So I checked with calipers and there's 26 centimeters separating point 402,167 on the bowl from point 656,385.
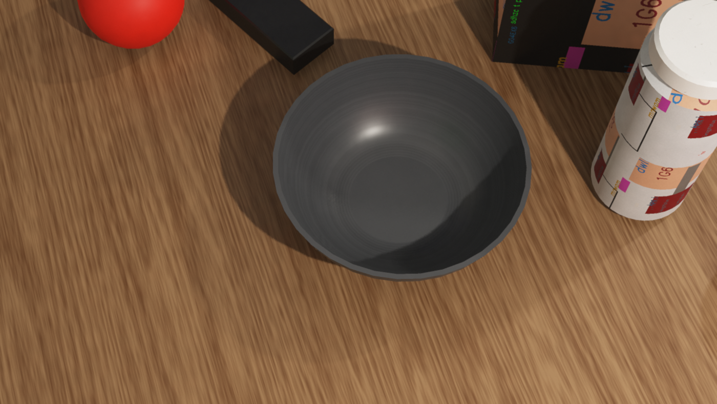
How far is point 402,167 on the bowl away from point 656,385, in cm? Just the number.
26
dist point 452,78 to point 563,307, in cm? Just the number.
19.9
